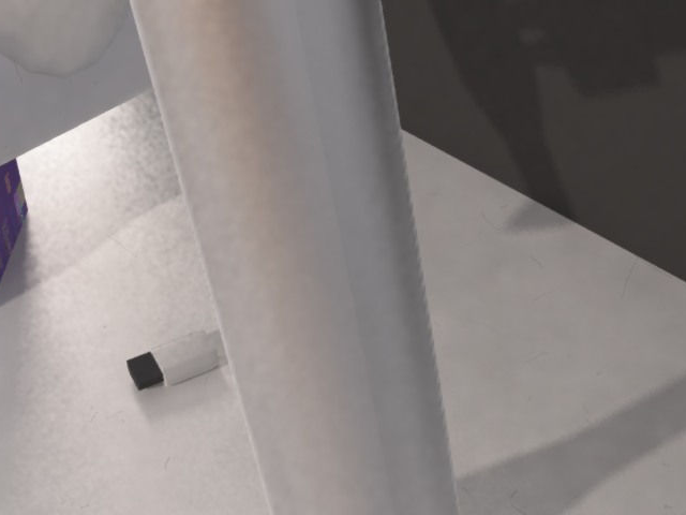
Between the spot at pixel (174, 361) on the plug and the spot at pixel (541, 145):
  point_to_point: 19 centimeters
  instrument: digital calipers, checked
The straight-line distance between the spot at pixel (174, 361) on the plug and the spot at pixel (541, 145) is 19 centimeters.
